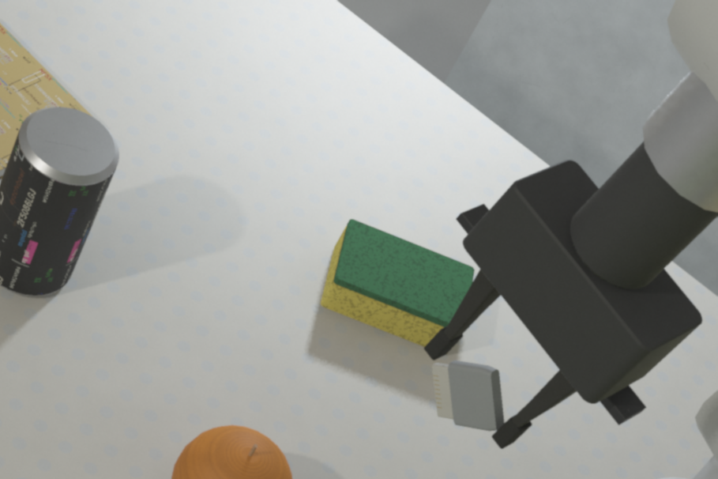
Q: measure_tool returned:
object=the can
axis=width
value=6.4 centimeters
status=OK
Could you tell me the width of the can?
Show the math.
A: Physical size = 6.4 cm (your figure)
Answer: 6.4 cm
